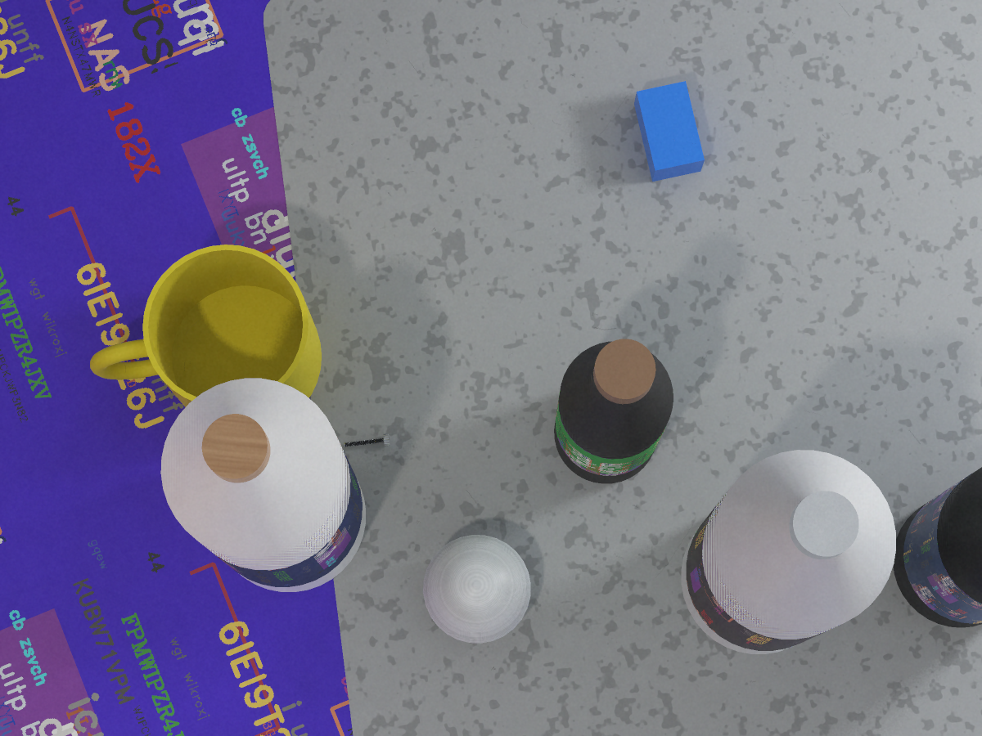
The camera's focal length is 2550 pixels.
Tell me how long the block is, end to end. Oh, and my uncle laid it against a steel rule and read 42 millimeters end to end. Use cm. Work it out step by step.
Physical size = 4.2 cm (given)
There's nothing to calculate: the length is 4.2 cm.
